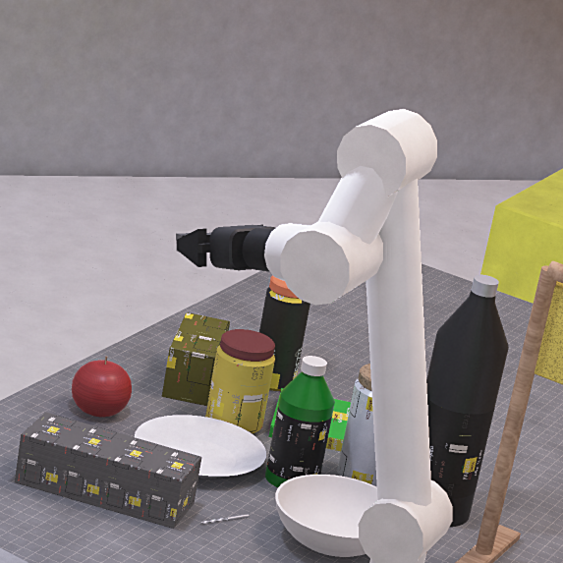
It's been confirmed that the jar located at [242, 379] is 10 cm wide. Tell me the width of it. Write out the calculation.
True size ≈ 10.0 cm (as stated)
No estimate is needed, so the answer is 10.0 cm.
